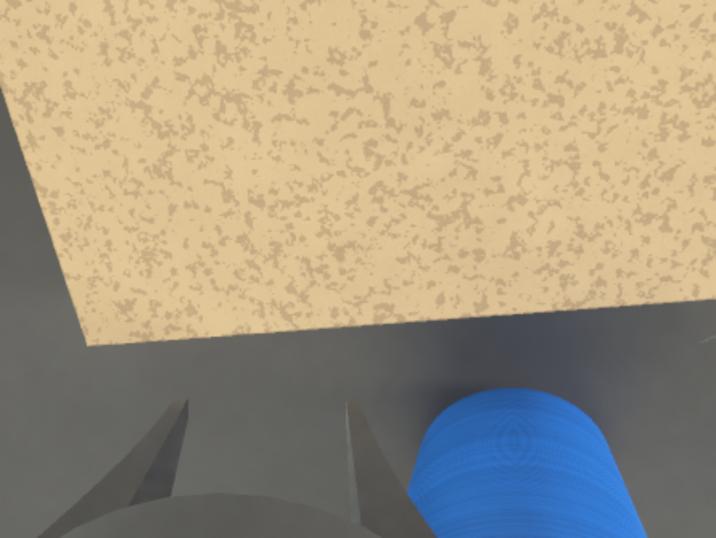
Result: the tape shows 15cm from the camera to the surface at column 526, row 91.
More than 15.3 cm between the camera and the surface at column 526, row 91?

no

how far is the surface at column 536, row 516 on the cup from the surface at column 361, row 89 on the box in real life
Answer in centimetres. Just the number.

8.6

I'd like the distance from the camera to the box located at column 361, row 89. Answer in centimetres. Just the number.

15.3

